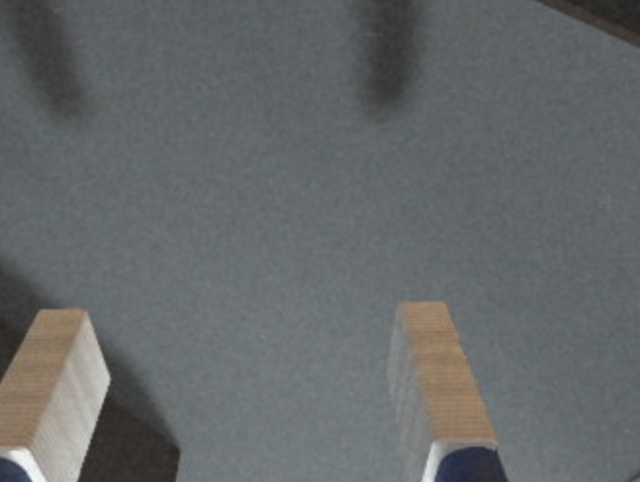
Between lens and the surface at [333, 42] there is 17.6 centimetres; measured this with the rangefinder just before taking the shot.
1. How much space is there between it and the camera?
17.6 centimetres
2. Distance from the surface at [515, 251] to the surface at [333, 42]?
approximately 11.5 centimetres
